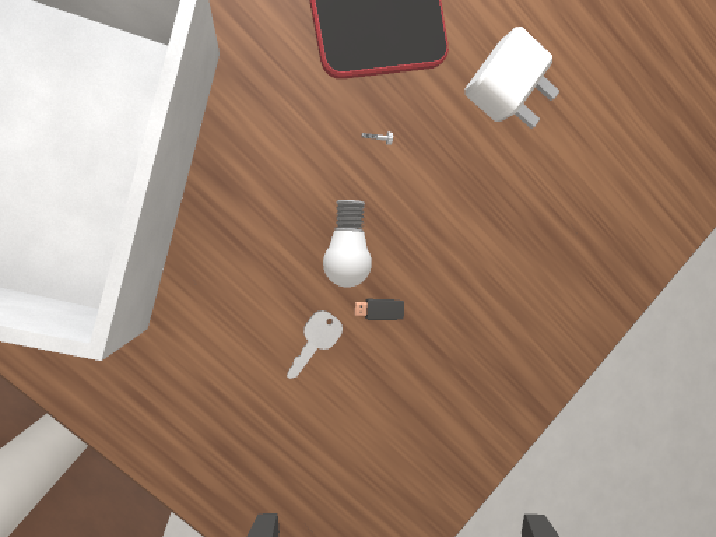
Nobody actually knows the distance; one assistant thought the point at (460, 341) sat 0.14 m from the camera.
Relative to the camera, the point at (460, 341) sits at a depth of 0.3 m.
